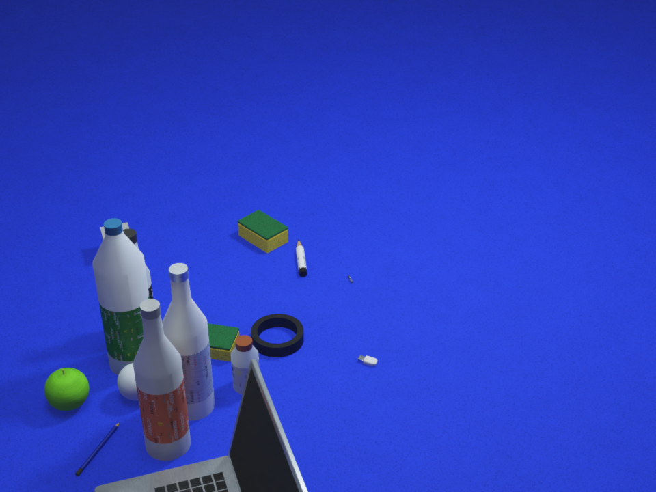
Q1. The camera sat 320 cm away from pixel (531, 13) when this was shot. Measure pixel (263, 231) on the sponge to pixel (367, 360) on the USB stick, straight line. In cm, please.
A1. 43 cm.

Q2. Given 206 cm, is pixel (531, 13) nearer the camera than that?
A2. No.

